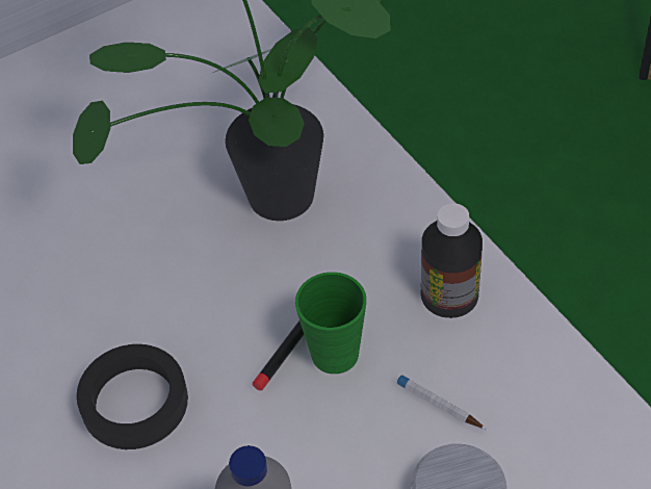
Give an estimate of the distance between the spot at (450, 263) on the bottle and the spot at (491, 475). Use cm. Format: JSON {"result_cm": 20.6}
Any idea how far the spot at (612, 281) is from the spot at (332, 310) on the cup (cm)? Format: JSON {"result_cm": 99.1}
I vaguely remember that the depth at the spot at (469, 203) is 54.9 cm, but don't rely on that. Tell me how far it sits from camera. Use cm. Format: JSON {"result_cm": 223}
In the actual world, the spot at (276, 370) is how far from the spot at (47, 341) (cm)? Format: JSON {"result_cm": 24.1}
